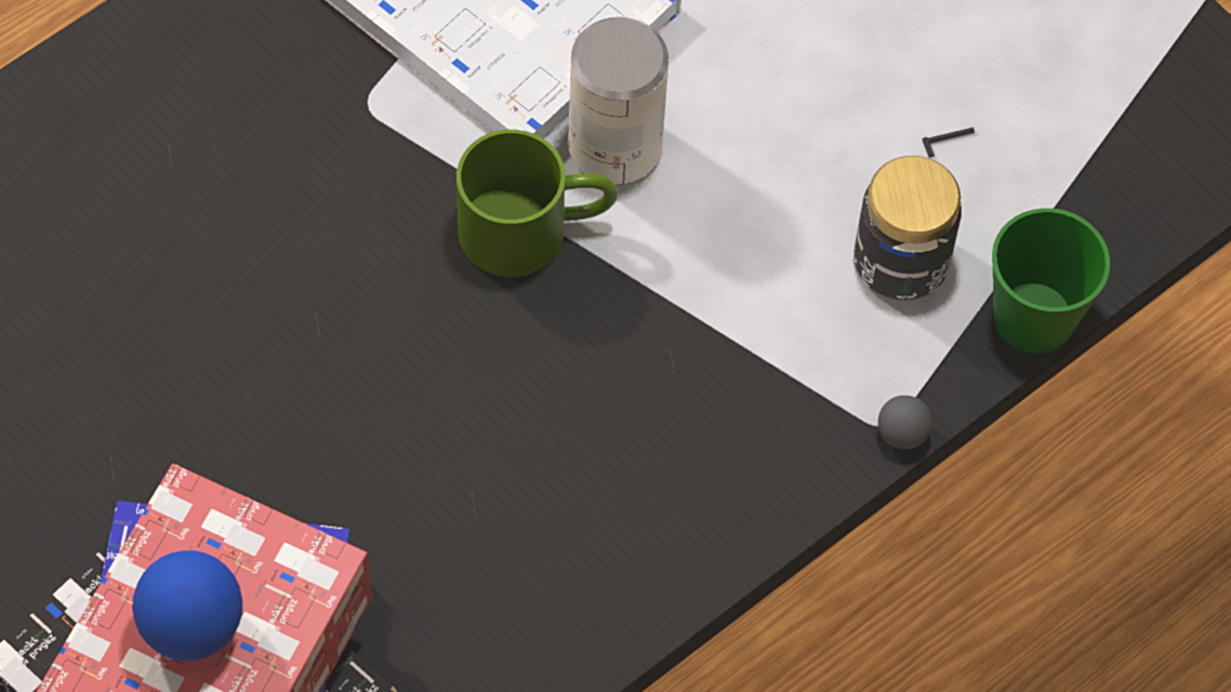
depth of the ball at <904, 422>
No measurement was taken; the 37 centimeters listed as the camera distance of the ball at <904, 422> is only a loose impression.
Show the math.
Actual size ≈ 3.6 cm
Opposite edges: (877, 421), (931, 421)
Size in the image = 931 − 877 = 54 px
Focal length ≈ 3390 px
Distance from the camera = focal length × actual size / size in the image = 3390 × 3.6 / 54 = 226.0 cm
